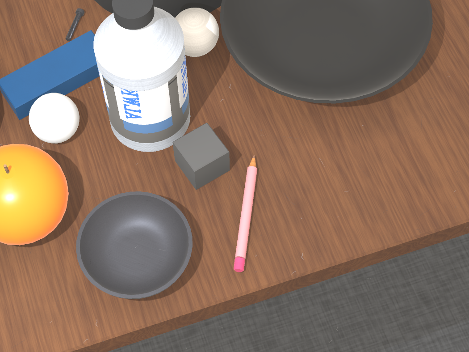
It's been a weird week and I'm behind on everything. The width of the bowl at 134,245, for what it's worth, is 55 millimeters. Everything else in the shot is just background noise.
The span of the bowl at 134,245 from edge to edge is 55 millimeters.
